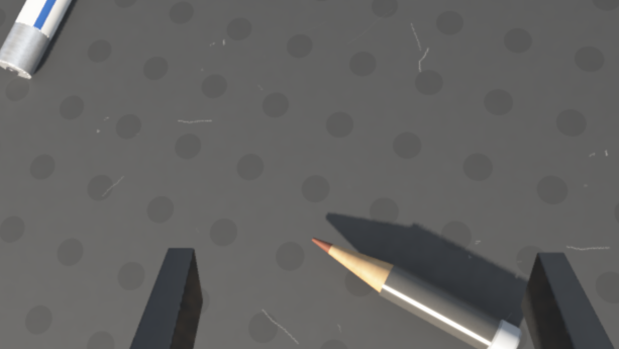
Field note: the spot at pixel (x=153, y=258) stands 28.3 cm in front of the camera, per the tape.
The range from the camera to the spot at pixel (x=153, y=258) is 28.3 cm.
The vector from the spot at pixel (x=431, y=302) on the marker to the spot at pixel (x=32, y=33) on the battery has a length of 23.2 cm.
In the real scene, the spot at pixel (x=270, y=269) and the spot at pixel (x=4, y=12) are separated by 20.5 cm, point to point.
